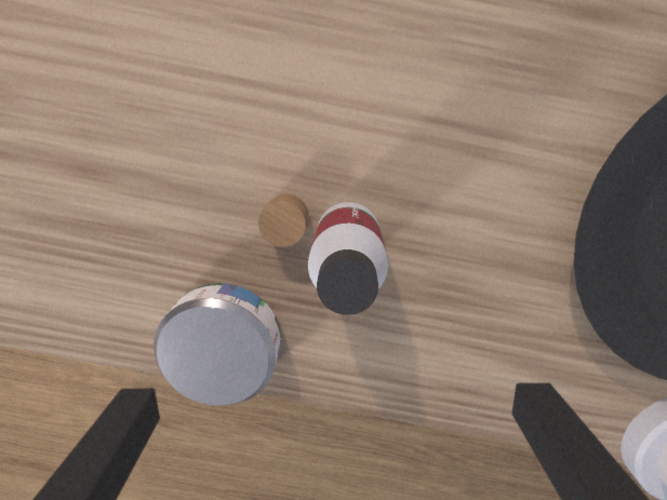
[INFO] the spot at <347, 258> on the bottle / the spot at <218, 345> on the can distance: 13.4 cm
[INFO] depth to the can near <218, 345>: 28.8 cm
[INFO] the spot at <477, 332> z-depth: 31.7 cm
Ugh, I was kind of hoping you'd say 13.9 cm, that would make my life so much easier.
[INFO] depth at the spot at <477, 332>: 31.7 cm
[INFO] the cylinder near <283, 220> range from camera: 27.2 cm
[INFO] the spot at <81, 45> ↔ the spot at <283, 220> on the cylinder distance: 16.7 cm
